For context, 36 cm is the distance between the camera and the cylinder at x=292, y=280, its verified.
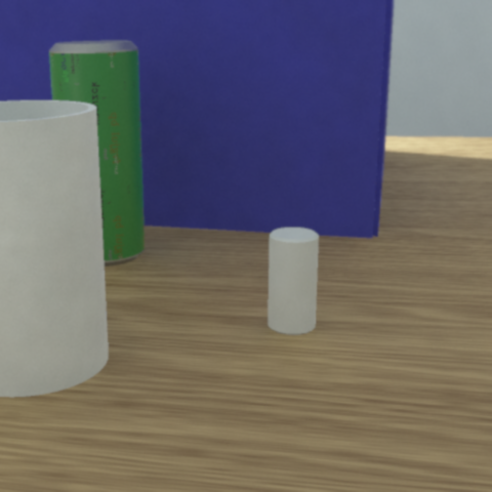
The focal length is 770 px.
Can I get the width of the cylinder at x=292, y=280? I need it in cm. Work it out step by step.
Distance ≈ 36.0 cm (from the question)
Edge pixels: (269, 280), (316, 282)
Apparent span = sqrt((316 - 269)^2 + (282 - 280)^2) = 47 px
Actual span = distance * apparent span / focal length = 36.0 * 47 / 770 = 2.2 cm
